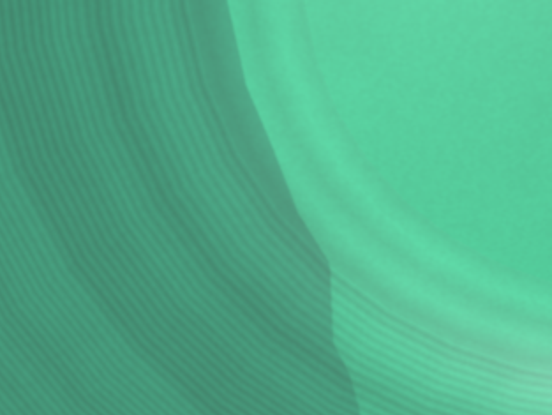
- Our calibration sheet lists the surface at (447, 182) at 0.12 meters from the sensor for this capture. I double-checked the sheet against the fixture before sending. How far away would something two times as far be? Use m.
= 0.24
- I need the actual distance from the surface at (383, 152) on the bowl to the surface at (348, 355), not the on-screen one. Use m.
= 0.021
